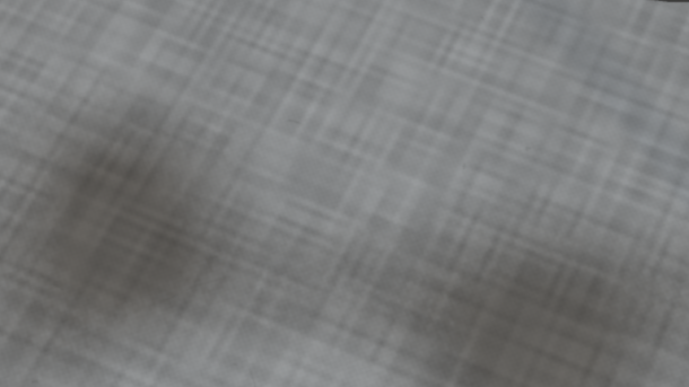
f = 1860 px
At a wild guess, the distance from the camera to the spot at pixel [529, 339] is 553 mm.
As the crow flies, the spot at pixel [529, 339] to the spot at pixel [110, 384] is 159 mm.
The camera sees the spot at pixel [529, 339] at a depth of 707 mm.
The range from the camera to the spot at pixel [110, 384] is 691 mm.
